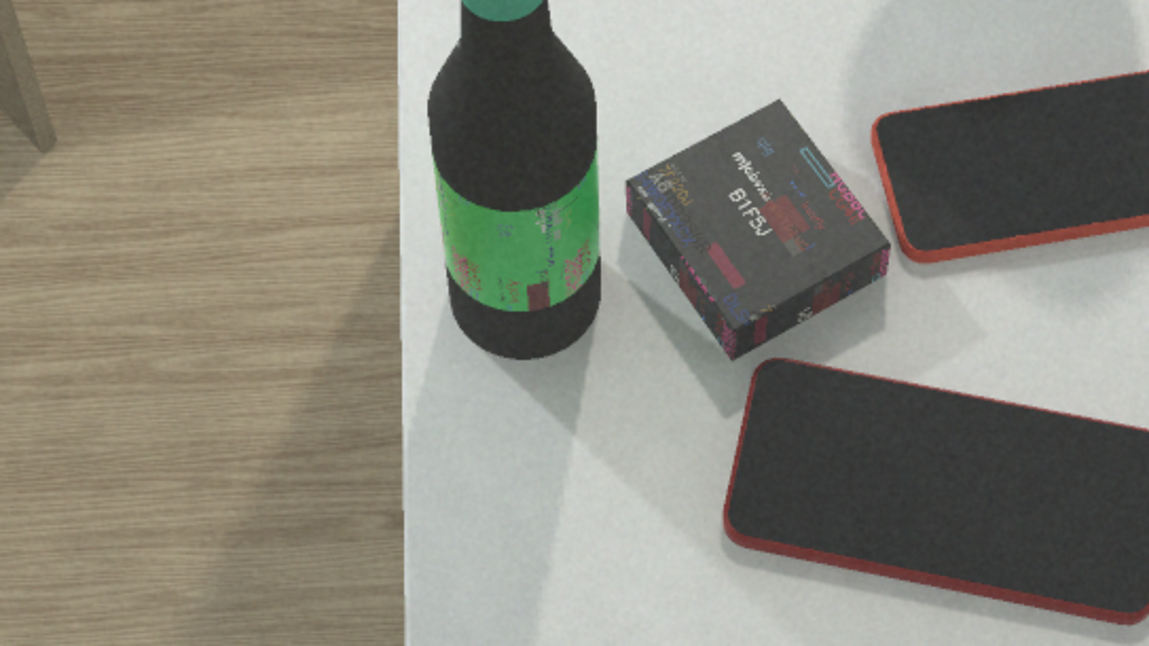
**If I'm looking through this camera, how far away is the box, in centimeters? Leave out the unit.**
109.4

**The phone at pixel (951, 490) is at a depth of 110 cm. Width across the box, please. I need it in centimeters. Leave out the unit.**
8

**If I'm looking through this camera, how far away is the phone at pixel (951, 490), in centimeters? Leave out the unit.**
110

